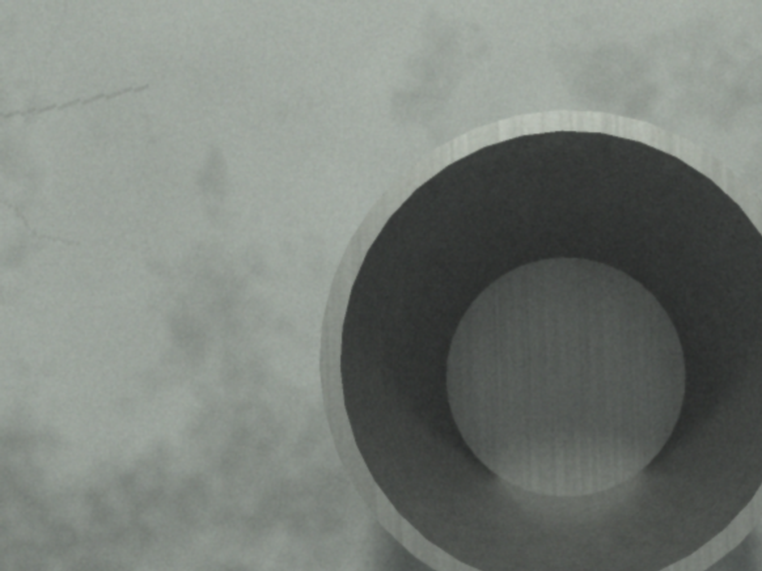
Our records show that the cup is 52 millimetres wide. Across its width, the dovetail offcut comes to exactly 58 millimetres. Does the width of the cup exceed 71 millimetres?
No
